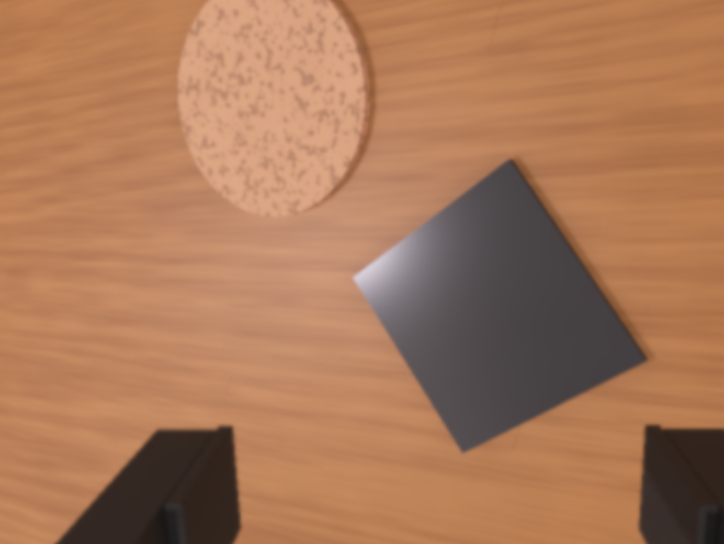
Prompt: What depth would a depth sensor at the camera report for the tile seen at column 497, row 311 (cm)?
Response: About 23.7cm

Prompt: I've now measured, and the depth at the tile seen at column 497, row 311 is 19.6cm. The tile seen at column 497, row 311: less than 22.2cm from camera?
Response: Yes

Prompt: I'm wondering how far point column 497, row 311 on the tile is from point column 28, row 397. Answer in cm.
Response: About 27cm

